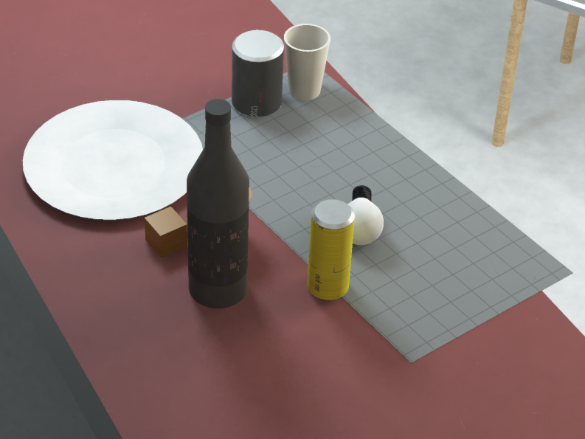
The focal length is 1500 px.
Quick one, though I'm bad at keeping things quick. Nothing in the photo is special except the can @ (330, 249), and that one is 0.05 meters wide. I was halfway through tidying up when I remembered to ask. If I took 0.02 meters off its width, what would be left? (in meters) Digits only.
0.03

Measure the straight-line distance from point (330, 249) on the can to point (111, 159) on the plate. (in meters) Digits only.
0.39

